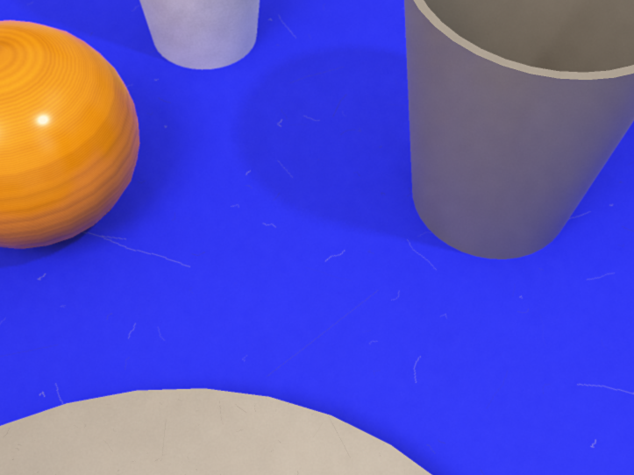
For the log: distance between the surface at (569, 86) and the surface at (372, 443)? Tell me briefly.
Just about 12.3 cm.
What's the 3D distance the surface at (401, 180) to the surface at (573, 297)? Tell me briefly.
It's about 8.3 cm.
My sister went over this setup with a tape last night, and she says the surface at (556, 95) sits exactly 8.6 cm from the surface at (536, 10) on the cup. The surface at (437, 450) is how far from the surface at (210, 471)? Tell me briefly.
It comes to 7 cm.
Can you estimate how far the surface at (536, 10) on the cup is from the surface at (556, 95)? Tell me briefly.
According to the information above, 8.6 cm.
